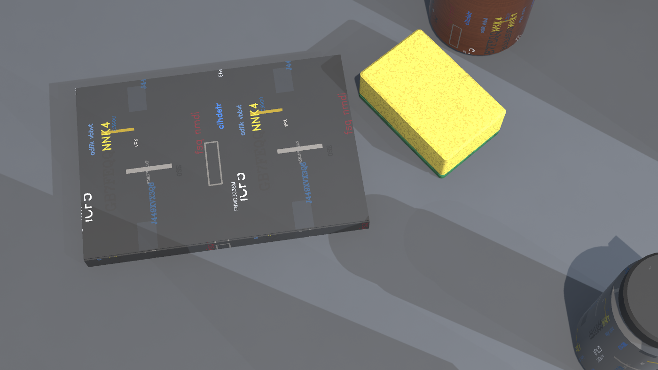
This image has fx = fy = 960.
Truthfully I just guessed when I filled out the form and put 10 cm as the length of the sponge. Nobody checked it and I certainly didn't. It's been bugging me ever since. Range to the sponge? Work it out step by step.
True size ≈ 10.8 cm
Edge pixels: (384, 54), (477, 149)
Apparent size = √((477 - 384)² + (149 - 54)²) = 133 px
Depth = focal length × true size / apparent size = 960 × 10.8 / 133 = 78.0 cm
